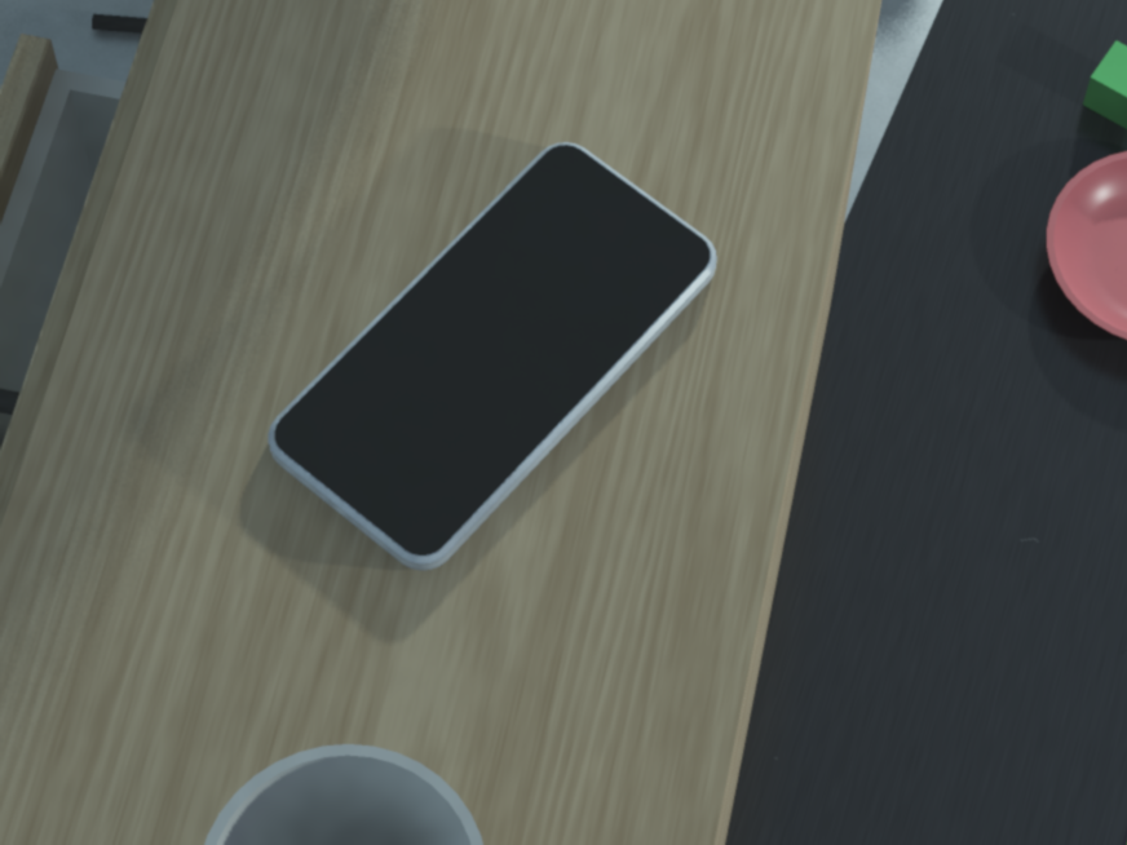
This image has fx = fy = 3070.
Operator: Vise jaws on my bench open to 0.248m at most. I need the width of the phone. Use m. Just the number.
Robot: 0.07
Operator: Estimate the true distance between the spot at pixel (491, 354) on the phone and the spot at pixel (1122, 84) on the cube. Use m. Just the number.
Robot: 0.422
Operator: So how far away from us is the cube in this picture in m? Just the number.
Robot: 1.278
